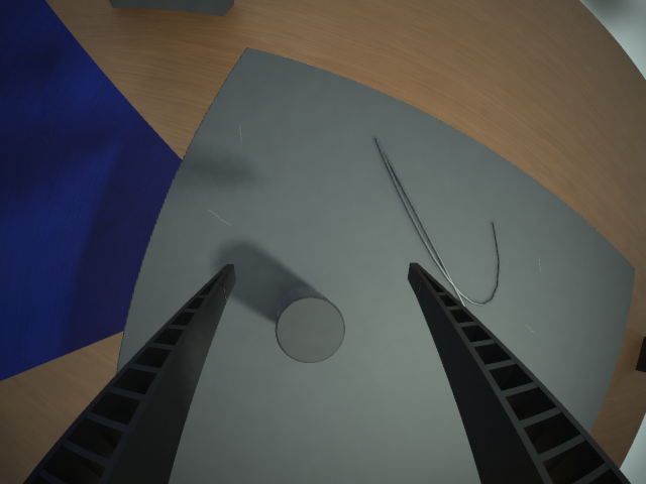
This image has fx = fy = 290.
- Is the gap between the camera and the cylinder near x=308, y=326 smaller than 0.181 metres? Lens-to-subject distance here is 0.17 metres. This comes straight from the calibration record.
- yes
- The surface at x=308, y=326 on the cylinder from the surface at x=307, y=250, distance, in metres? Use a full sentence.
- A string stretched from the surface at x=308, y=326 on the cylinder to the surface at x=307, y=250 would measure 0.089 metres.
